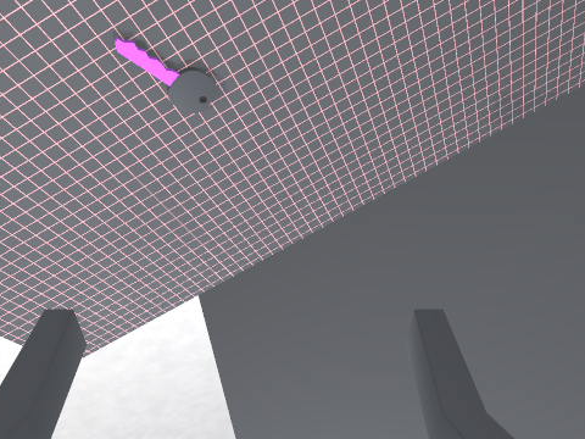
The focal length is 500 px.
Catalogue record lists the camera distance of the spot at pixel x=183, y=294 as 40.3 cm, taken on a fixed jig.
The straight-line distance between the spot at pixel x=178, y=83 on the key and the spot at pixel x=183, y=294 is 19.4 cm.
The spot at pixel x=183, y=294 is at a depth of 40.3 cm.
